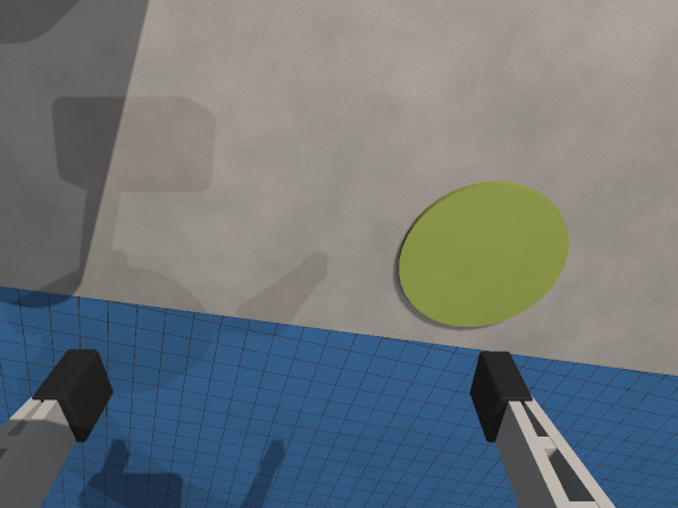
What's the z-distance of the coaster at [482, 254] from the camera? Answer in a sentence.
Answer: Measured from the camera, the coaster at [482, 254] is 233 millimetres away.
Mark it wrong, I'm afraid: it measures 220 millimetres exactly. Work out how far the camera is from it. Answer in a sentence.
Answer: The distance from the camera to the coaster at [482, 254] is 220 millimetres.
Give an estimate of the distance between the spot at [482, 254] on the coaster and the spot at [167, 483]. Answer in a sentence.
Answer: The 3D distance between the spot at [482, 254] on the coaster and the spot at [167, 483] comes to 296 millimetres.
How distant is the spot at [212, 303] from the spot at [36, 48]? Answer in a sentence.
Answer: Going straight from the spot at [36, 48] to the spot at [212, 303] covers 140 millimetres.
